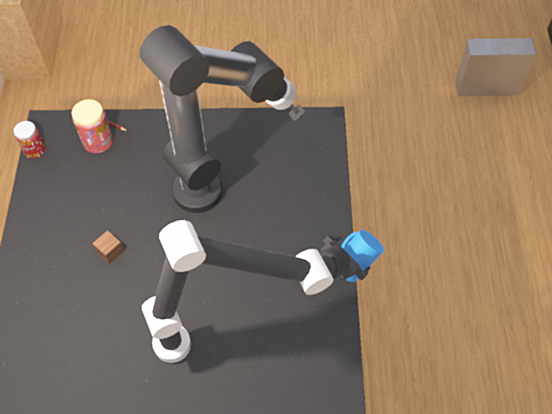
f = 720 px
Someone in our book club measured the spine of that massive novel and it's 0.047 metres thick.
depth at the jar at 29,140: 2 metres.
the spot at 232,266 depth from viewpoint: 1.5 metres.
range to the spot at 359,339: 1.8 metres.
